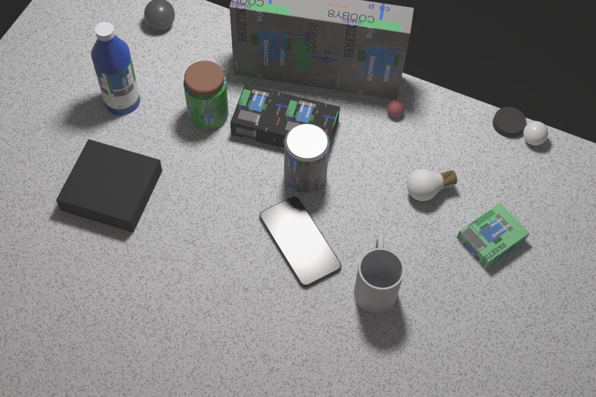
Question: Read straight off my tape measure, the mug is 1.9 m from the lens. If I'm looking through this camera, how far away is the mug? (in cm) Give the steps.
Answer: Depth ≈ 190.0 cm (from the question)
So the depth is 190.0 cm.
